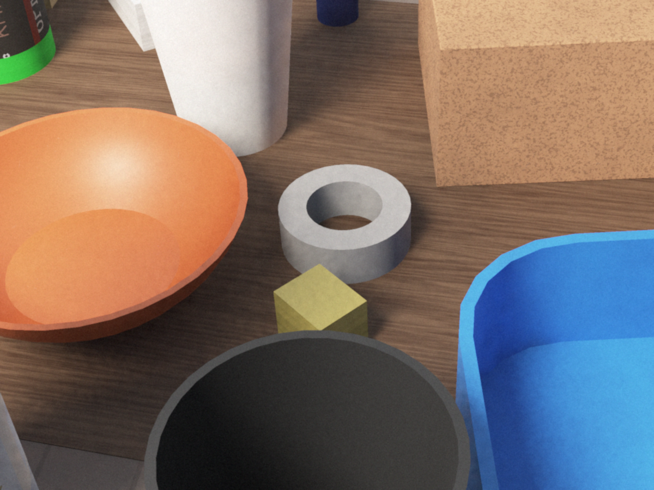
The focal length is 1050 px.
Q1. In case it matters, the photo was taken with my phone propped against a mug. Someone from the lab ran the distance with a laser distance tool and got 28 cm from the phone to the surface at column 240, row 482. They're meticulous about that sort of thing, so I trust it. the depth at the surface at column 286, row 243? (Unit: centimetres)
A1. 38.6 centimetres from the camera.

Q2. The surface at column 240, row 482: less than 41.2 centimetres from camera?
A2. Yes

